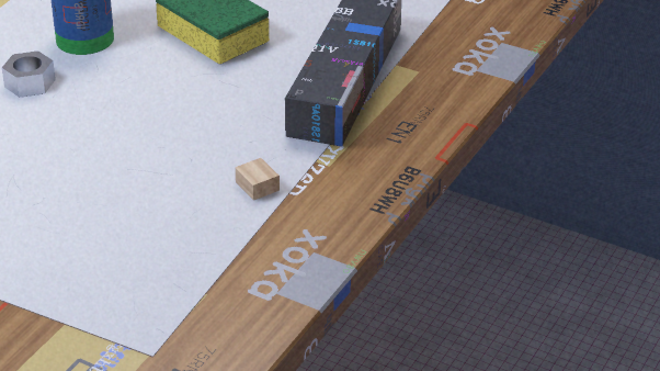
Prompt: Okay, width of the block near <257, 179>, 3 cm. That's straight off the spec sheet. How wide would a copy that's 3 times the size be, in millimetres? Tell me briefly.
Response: It works out to 90mm.

